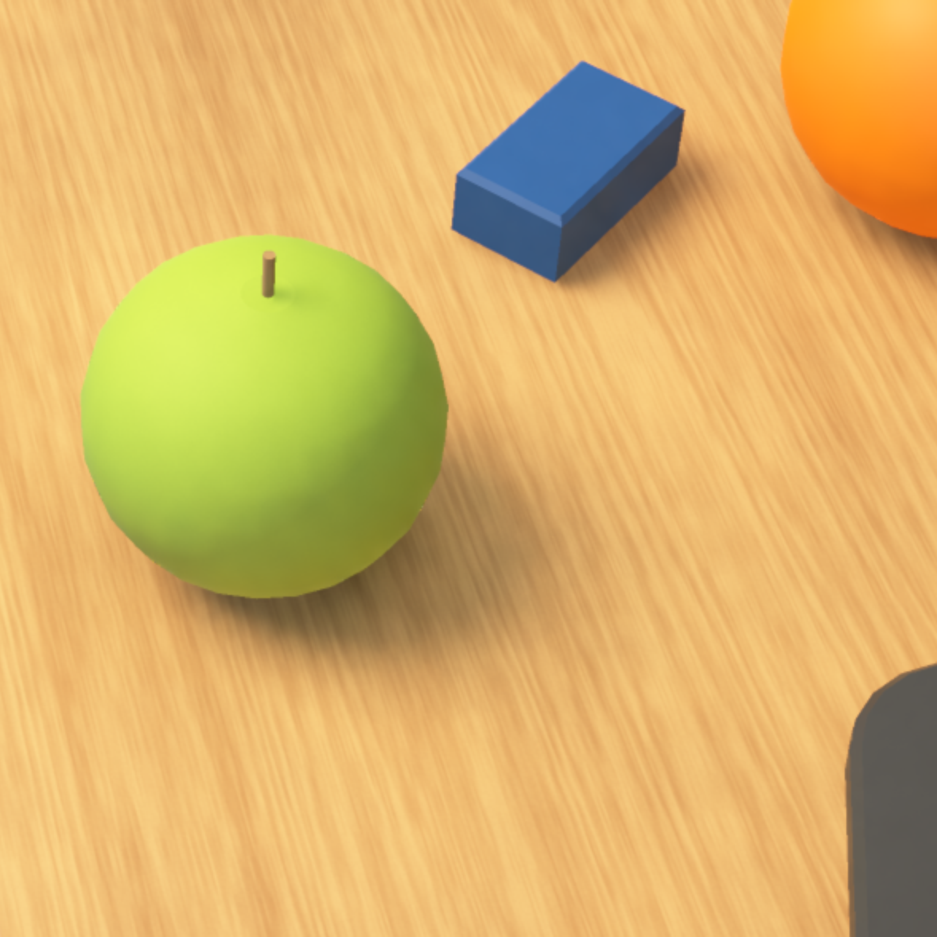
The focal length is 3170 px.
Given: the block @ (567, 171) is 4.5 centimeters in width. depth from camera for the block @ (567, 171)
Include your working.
True size ≈ 4.5 cm (given)
Edge pixels: (518, 118), (618, 221)
Size in the image = √((618 - 518)² + (221 - 118)²) = 144 px
Distance from the camera = focal length × true size / size in the image = 3170 × 4.5 / 144 = 99.1 cm
